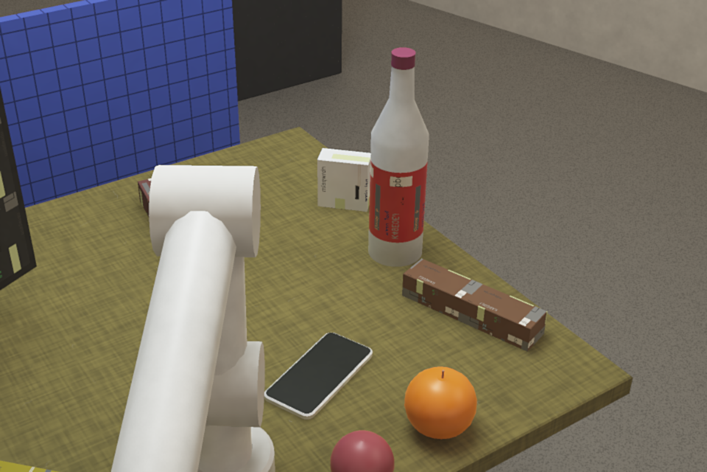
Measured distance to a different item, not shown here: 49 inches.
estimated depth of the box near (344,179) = 57.9 inches
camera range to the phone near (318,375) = 46.4 inches
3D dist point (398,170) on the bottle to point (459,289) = 6.8 inches
